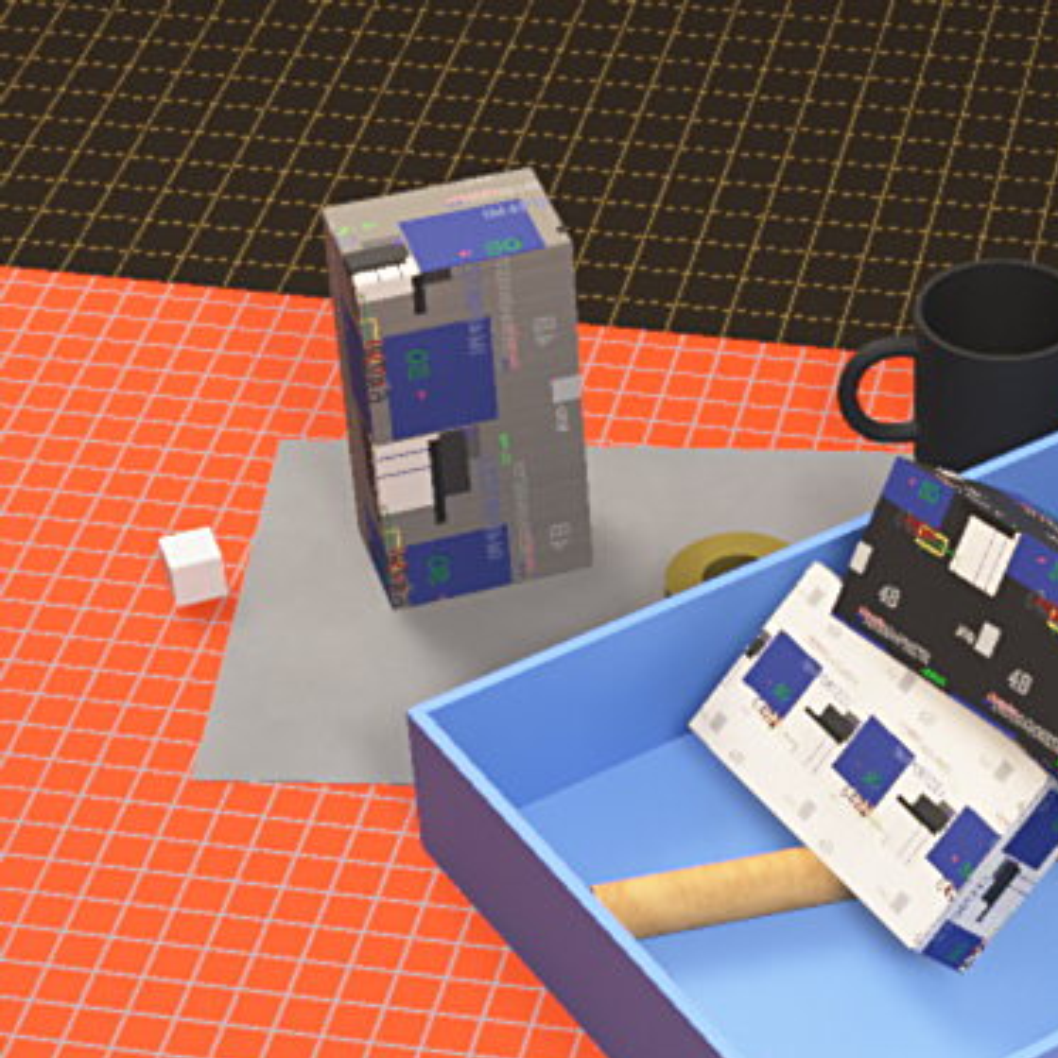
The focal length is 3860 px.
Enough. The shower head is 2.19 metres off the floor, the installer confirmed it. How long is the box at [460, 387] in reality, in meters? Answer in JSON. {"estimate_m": 0.18}
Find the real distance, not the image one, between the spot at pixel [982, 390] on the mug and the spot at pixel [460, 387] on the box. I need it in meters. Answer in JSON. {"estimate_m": 0.24}
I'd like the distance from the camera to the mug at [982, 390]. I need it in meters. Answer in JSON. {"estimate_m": 1.73}
